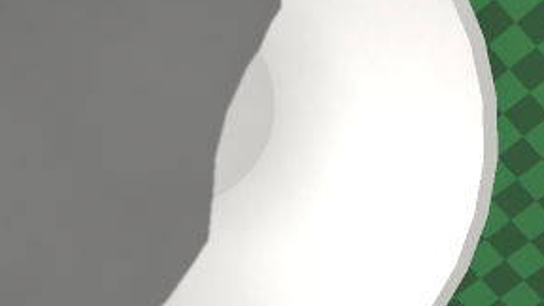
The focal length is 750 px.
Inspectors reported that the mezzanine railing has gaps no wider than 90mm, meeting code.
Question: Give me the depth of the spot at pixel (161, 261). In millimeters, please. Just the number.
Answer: 223

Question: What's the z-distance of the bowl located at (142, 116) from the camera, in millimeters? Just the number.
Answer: 211

